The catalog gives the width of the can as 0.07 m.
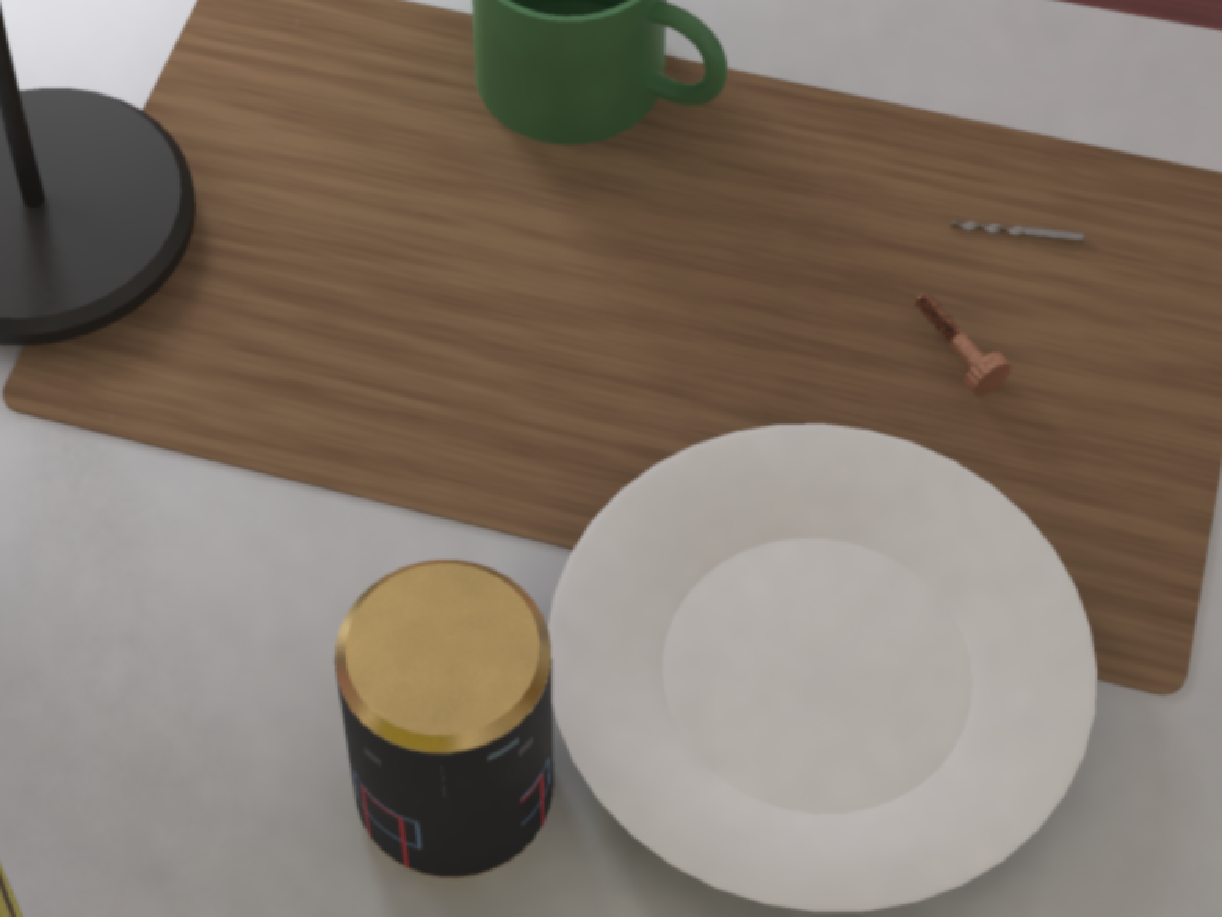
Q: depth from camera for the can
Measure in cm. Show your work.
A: Physical span = 7.0 cm, as given
Opposite edges: (343, 718), (552, 718)
Apparent span = 552 - 343 = 209 px
Focal length ≈ 2600 px
Distance from the camera = focal length × physical span / apparent span = 2600 × 7.0 / 209 = 87.1 cm
